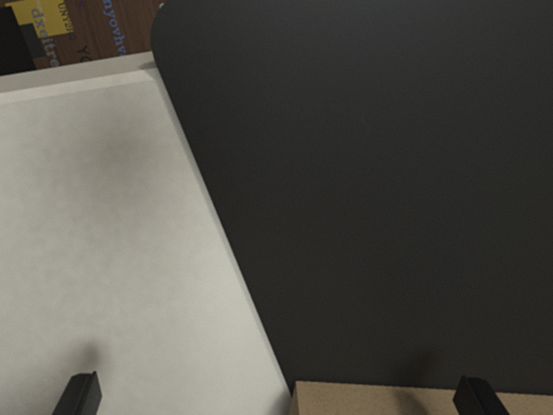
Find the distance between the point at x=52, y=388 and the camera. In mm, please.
about 143 millimeters
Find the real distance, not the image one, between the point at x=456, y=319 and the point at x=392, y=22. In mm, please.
about 89 millimeters
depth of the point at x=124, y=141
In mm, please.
about 99 millimeters
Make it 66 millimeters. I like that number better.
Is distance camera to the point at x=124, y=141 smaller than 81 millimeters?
no
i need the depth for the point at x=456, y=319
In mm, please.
about 131 millimeters
